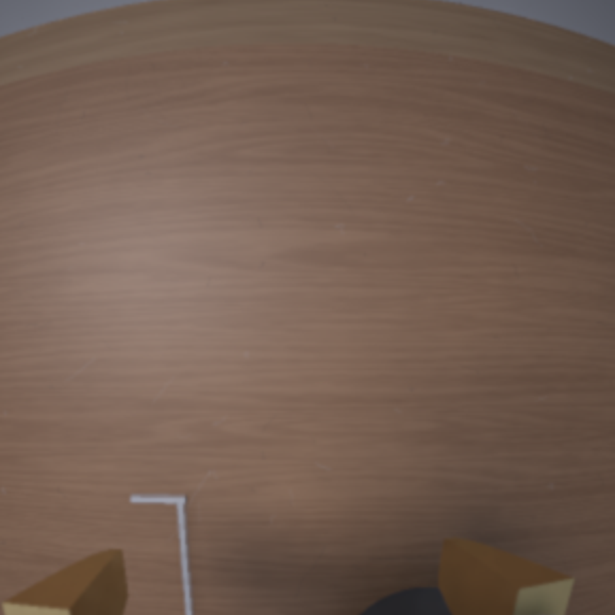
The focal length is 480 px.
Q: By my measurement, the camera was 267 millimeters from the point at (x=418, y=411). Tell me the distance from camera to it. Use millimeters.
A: 267
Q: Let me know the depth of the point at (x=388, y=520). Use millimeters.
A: 262
